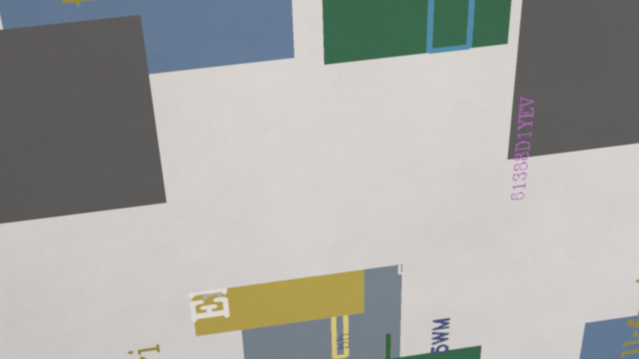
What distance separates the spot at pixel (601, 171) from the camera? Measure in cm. About 26.6 cm from the camera.
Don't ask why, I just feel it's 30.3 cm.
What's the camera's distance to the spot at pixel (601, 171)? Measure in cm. It's about 26.6 cm away.
